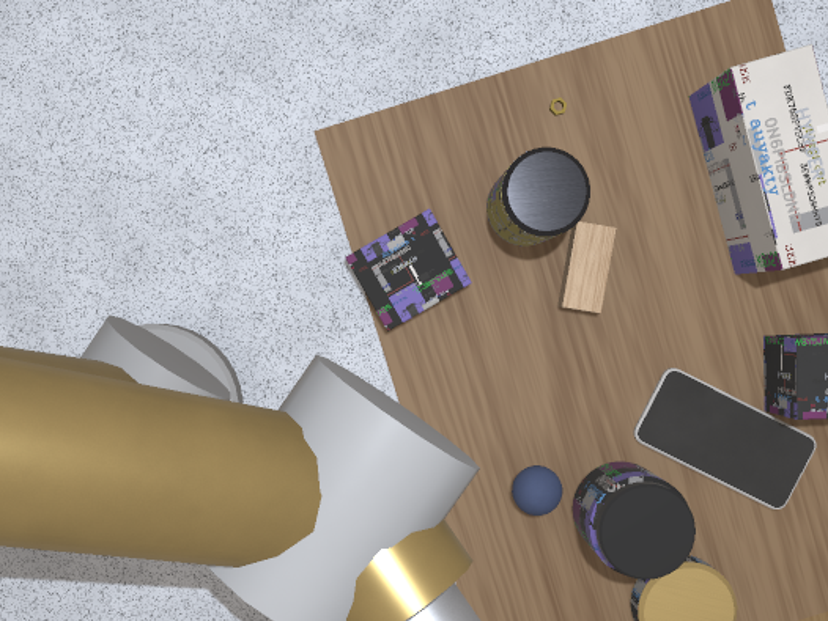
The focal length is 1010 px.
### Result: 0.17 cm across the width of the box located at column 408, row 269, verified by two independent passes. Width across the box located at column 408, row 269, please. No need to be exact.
That 0.17 cm doesn't fit this picture. I'd estimate 8 cm.

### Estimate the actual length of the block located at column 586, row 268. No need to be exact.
7 cm

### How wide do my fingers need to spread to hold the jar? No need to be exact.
8 cm

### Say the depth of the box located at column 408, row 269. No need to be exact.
84 cm

